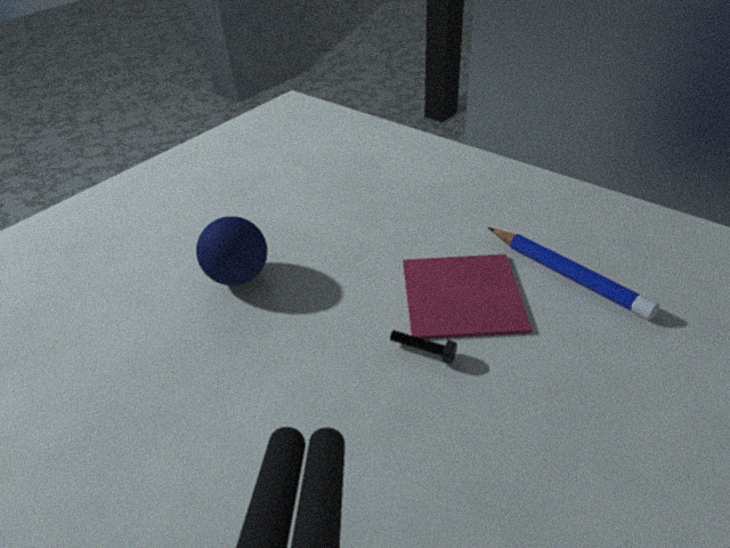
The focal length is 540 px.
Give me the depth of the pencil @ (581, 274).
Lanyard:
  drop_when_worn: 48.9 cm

Its depth is about 29.9 cm.

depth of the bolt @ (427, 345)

Roughly 26.7 cm from the viewpoint.

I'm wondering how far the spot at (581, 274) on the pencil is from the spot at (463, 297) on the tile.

roughly 6.6 cm

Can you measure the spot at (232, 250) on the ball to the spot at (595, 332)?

Straight line: 19.5 cm.

